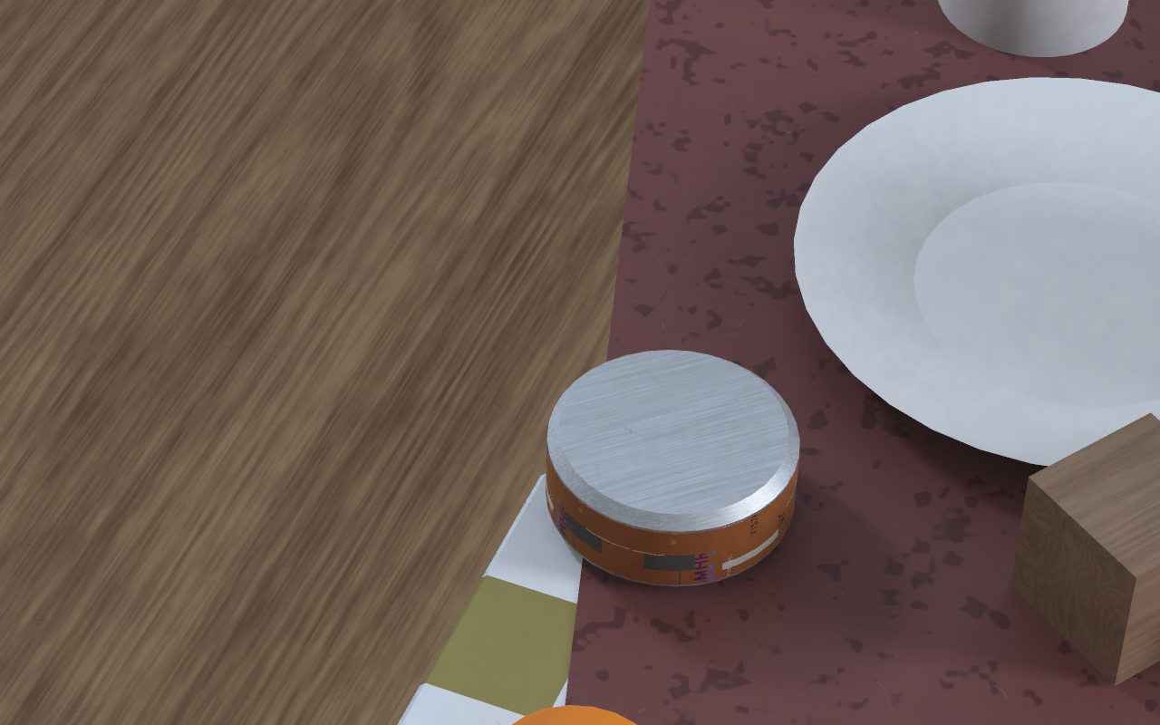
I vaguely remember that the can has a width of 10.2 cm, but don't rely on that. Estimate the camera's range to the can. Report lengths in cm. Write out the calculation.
Physical size ≈ 8.3 cm
Opposite edges: (547, 464), (797, 471)
Apparent size = √((797 - 547)² + (471 - 464)²) = 250 px
Focal length ≈ 3520 px
Depth = focal length × physical size / apparent size = 3520 × 8.3 / 250 = 116.9 cm
